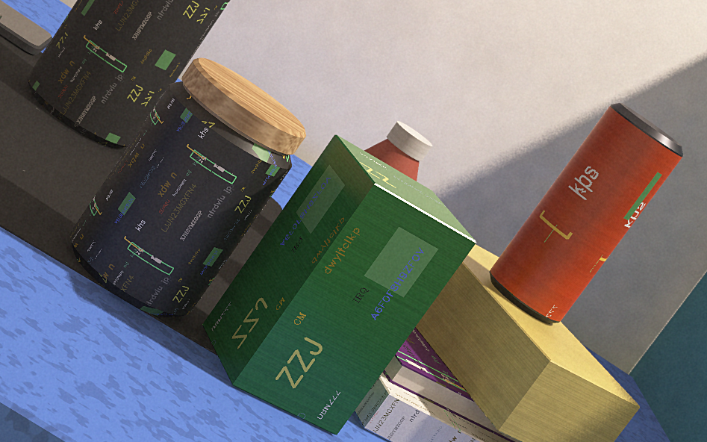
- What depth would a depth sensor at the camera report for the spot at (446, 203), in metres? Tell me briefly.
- The camera is 1.619 m from the spot at (446, 203).
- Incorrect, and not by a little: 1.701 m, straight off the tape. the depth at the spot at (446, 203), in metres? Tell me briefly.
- That's 1.701 m.
